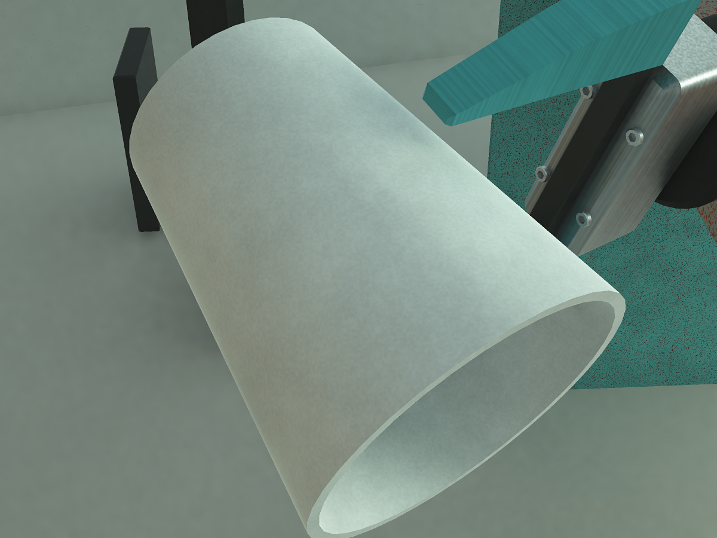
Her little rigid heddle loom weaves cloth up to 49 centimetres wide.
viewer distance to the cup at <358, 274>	19.8 centimetres
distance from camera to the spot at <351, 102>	22.6 centimetres
